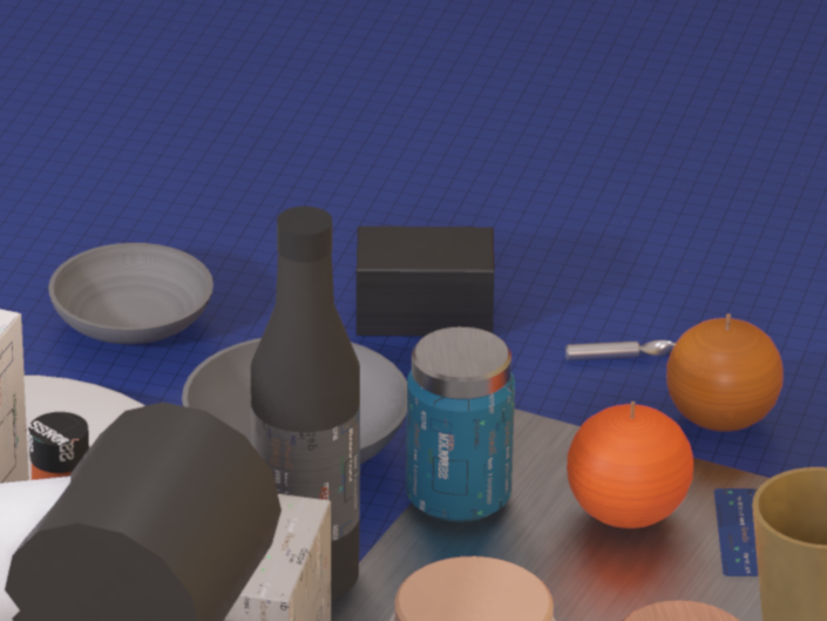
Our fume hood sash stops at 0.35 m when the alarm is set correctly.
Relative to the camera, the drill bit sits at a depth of 2.52 m.
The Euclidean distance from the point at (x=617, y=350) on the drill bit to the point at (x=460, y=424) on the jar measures 0.21 m.
